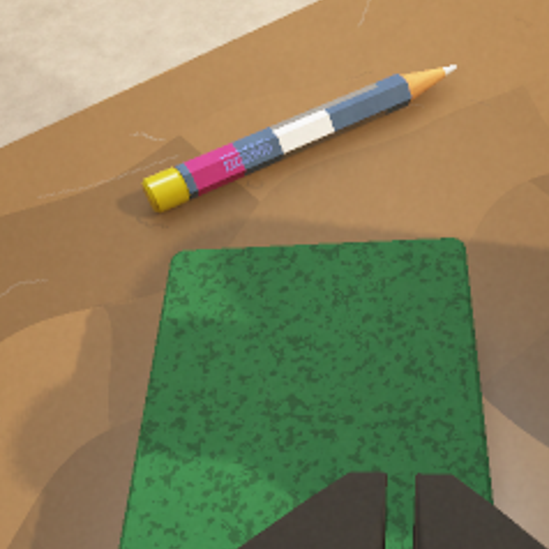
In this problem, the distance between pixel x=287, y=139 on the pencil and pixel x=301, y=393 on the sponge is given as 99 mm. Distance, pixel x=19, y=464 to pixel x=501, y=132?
156 mm.

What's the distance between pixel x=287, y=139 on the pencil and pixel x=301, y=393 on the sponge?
99 mm.

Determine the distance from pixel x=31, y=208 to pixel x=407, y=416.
137 mm.

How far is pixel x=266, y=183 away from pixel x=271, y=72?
52 mm.

